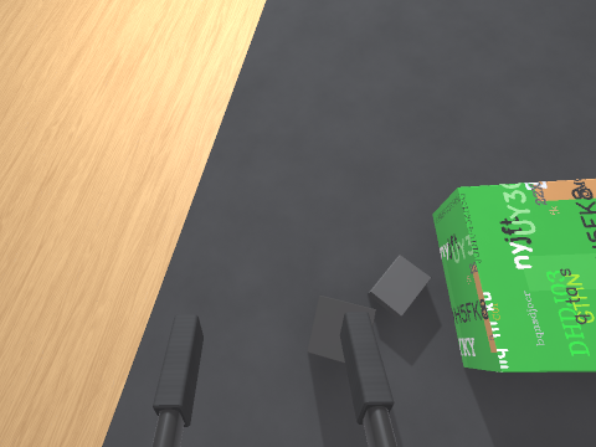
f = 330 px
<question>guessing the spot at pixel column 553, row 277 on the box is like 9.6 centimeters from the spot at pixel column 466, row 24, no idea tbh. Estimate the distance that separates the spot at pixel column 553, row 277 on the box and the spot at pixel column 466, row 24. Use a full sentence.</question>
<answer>The 3D distance between the spot at pixel column 553, row 277 on the box and the spot at pixel column 466, row 24 comes to 31 centimeters.</answer>
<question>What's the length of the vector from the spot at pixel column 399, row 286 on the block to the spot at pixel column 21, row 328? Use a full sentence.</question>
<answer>Taking depth into account, the spot at pixel column 399, row 286 on the block and the spot at pixel column 21, row 328 are 145 centimeters apart.</answer>
